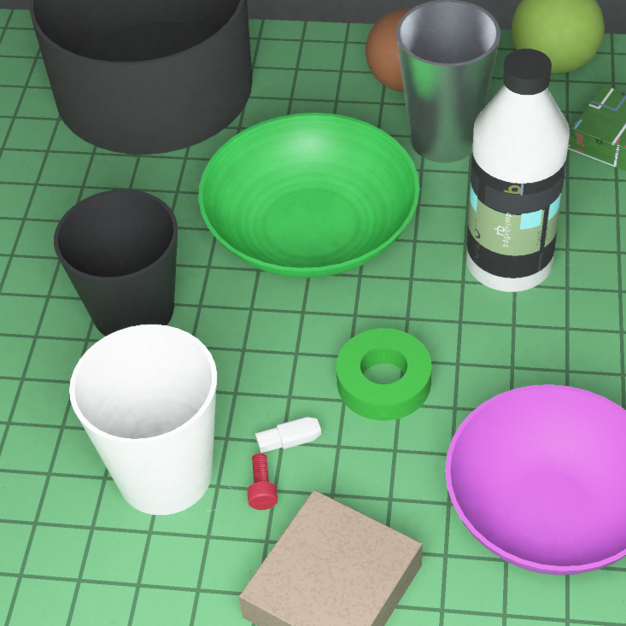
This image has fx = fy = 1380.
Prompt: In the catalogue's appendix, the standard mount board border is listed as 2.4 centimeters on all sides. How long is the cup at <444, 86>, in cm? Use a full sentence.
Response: The longest visible dimension of the cup at <444, 86> is 12.2 centimeters.

